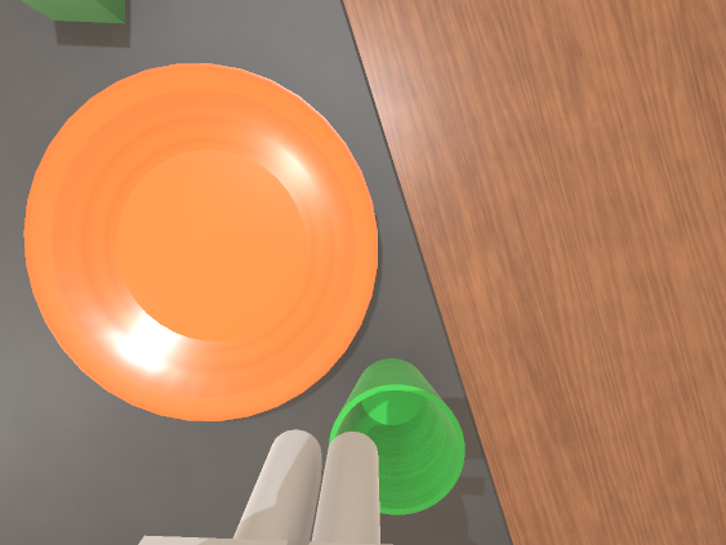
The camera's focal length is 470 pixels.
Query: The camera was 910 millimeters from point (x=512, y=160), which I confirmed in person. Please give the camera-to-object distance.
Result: 910 millimeters, as you mentioned.
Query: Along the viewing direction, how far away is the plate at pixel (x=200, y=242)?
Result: That's 308 millimeters.
